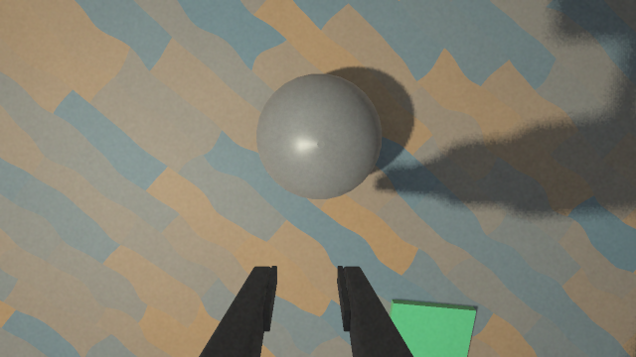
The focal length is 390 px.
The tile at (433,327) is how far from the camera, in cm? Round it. 26 centimetres
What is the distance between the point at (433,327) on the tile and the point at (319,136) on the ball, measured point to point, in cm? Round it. 17 centimetres
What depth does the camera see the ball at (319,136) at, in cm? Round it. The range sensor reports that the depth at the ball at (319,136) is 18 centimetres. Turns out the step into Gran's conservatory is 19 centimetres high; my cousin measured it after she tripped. 18 centimetres
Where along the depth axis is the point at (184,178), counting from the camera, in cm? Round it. 25 centimetres
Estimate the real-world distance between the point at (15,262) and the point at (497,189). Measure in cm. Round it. 33 centimetres
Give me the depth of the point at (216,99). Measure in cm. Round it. 24 centimetres
